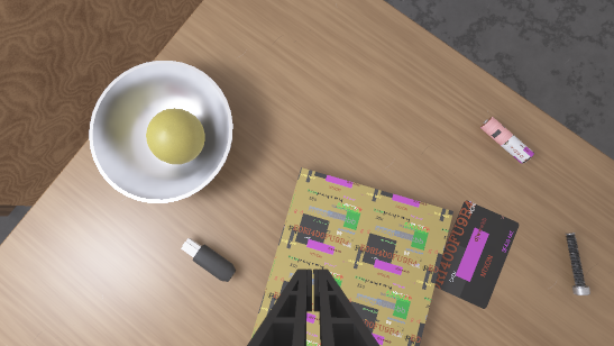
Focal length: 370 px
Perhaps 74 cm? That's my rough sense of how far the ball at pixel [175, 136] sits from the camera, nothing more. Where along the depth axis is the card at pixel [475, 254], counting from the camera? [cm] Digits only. 35
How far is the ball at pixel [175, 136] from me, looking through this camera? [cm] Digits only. 31
